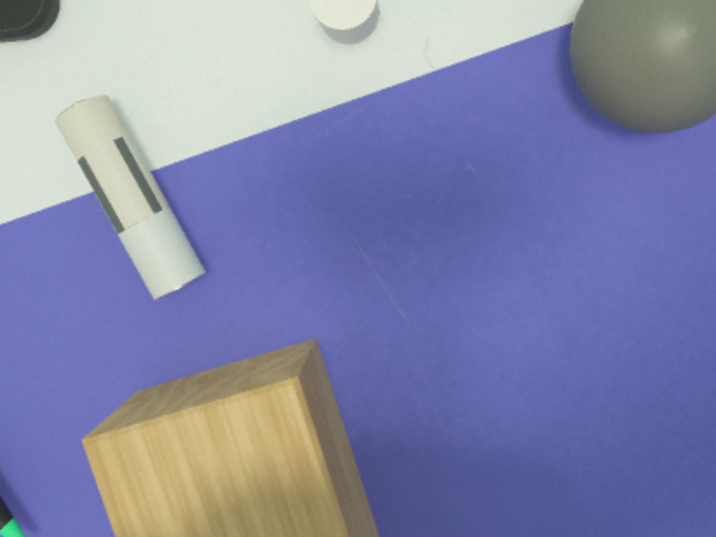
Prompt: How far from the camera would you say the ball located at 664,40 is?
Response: 0.167 m

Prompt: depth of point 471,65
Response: 0.208 m

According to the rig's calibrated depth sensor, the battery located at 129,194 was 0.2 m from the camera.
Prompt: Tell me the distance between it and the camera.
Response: 0.2 m

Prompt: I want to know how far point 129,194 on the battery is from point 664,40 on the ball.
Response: 0.123 m

